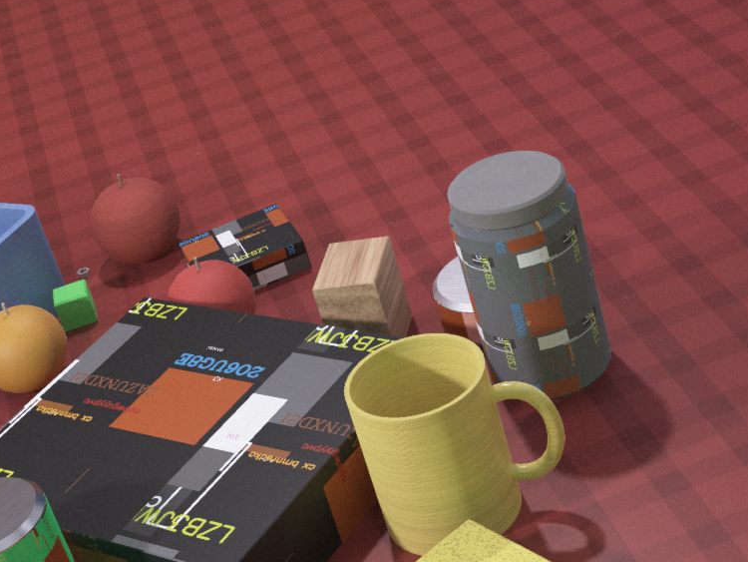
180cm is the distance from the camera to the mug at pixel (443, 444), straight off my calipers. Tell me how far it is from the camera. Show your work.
Distance: about 180.0 cm, as given
No estimate is needed, so the answer is 180.0 cm.
